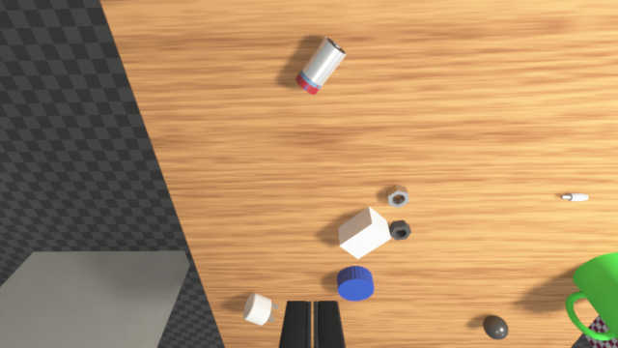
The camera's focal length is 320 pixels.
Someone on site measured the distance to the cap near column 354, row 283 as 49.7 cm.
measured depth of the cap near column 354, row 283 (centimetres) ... 49.7
